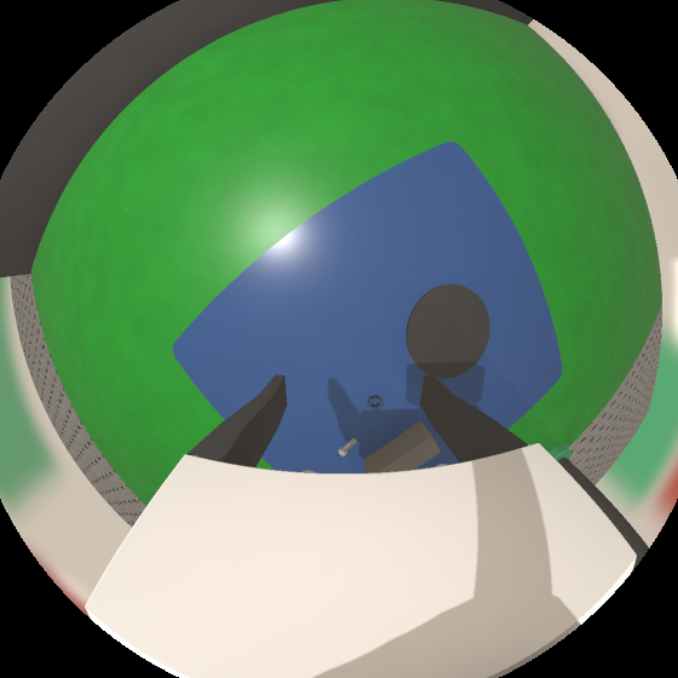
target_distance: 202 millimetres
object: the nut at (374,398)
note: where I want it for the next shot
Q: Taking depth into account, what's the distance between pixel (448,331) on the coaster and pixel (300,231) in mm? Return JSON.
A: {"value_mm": 162}
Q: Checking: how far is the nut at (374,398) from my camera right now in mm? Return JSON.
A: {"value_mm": 214}
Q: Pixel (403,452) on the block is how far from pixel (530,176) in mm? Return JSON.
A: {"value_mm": 354}
